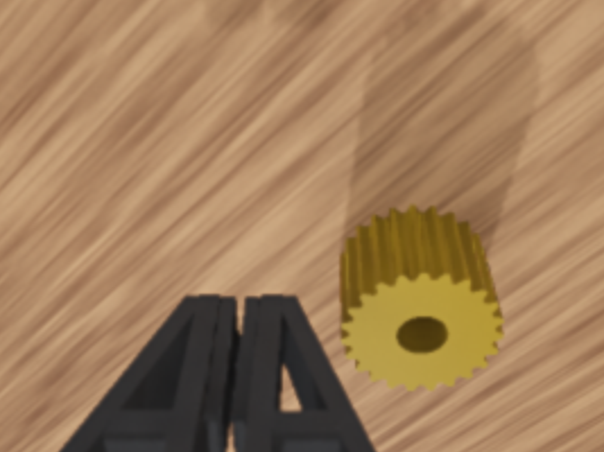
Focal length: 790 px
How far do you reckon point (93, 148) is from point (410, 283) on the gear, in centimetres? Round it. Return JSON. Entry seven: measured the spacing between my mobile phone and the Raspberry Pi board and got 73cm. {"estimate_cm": 5}
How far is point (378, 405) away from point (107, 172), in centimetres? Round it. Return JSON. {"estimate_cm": 6}
